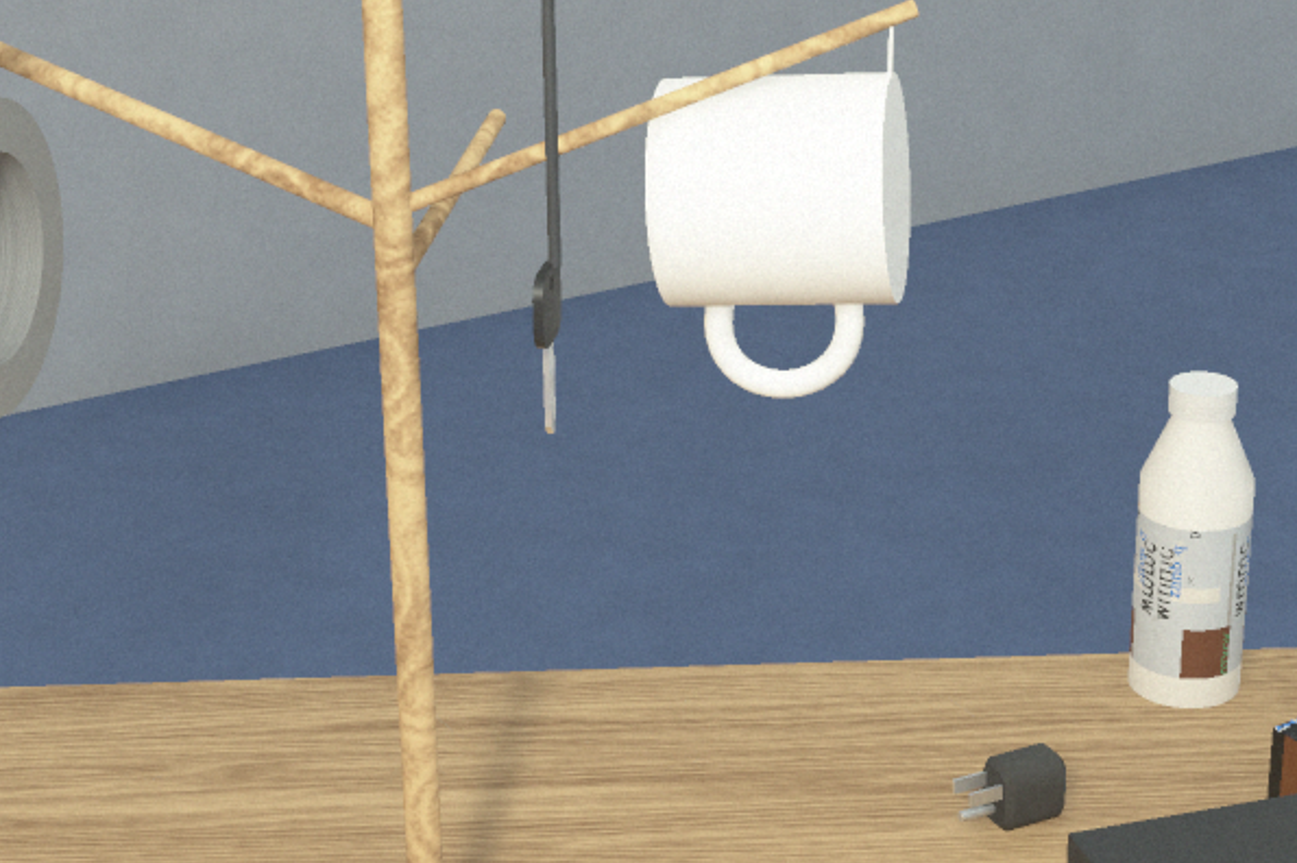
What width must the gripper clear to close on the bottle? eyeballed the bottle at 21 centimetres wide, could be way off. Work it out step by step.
Distance ~ 120.4 cm
Opposite edges: (1136, 536), (1249, 543)
Apparent size = sqrt((1249 - 1136)**2 + (543 - 536)**2) = 113 px
Focal length ~ 2680 px
Real size = distance * apparent size / focal length = 120.4 * 113 / 2680 = 5.1 cm
